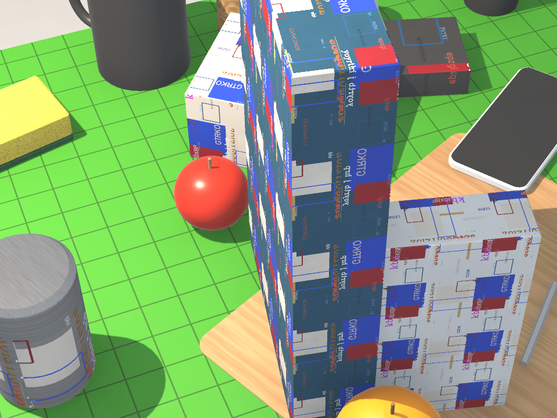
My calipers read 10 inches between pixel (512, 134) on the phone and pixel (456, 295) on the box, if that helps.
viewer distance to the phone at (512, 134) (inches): 31.7
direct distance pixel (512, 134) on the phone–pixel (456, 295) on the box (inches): 10
